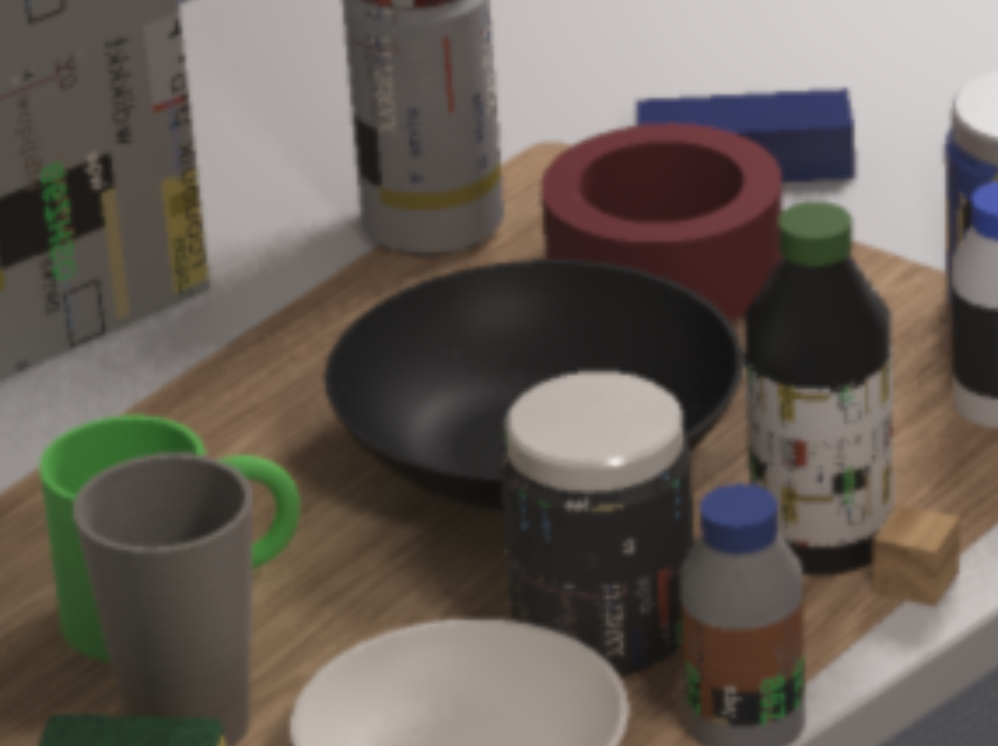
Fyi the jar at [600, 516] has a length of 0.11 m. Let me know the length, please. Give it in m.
0.11 m
